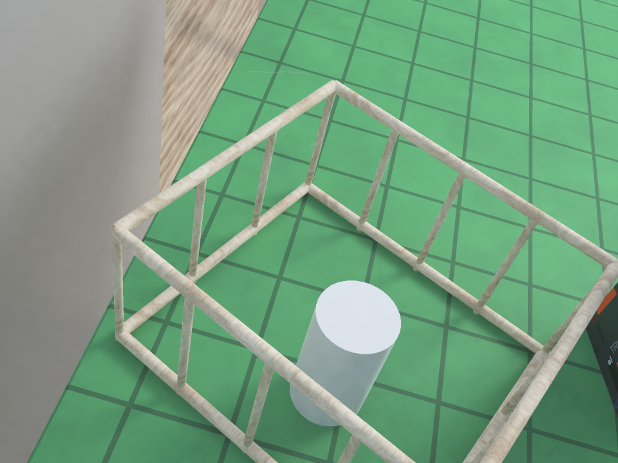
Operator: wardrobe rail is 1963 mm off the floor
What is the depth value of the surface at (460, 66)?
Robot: 625 mm
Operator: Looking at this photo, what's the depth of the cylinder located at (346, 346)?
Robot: 322 mm
